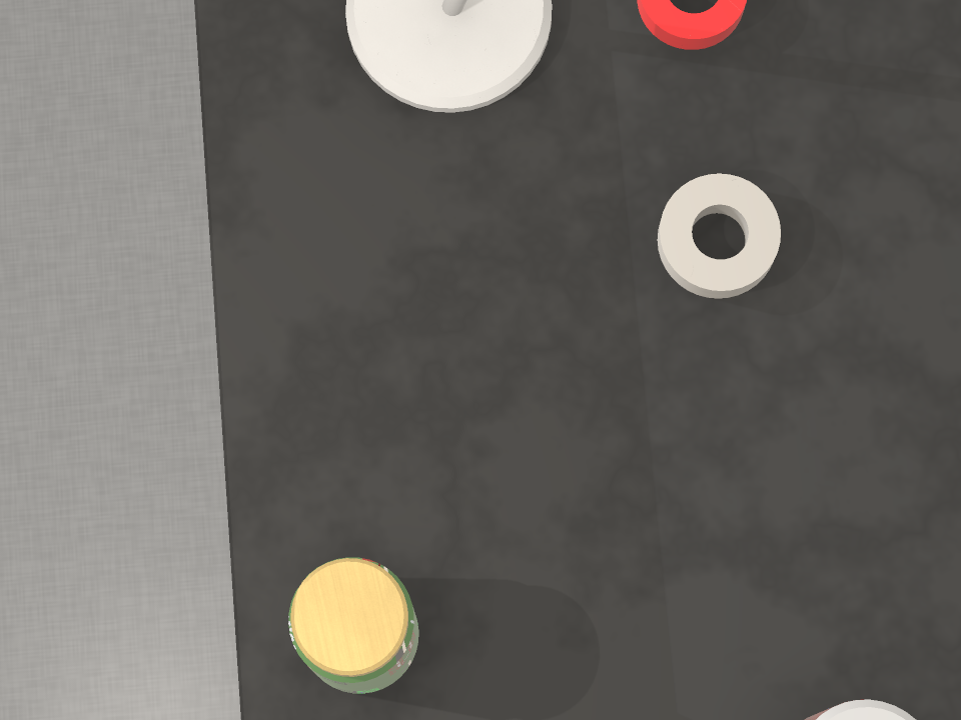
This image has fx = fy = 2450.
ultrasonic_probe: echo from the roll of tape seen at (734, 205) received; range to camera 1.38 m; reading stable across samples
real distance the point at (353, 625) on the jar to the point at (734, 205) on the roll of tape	0.33 m.
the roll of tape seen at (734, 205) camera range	1.38 m.
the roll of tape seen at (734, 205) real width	0.07 m.
